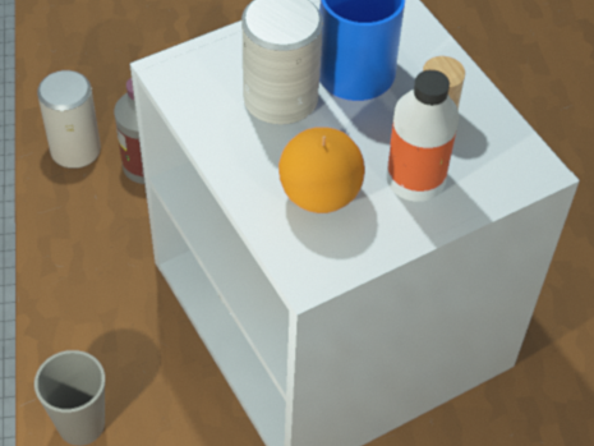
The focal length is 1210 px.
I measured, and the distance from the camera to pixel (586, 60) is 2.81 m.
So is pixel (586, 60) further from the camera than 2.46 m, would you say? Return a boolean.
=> true
